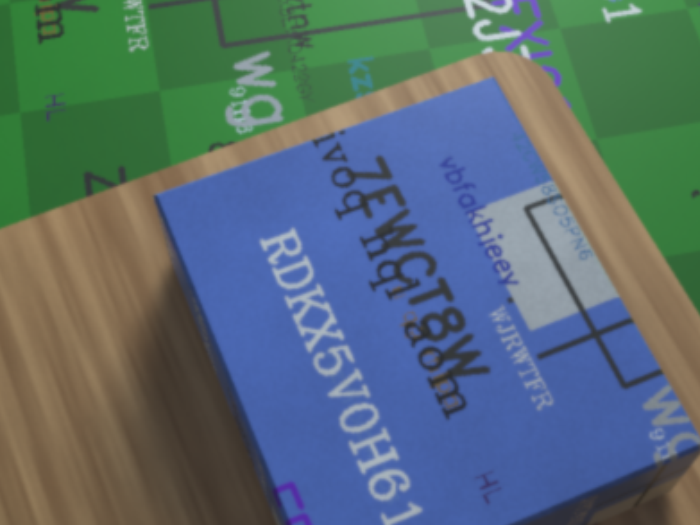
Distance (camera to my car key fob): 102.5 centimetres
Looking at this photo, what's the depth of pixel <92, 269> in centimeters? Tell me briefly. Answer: It's roughly 25.9cm from the lens.
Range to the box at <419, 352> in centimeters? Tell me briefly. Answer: I'd estimate 22.1cm.
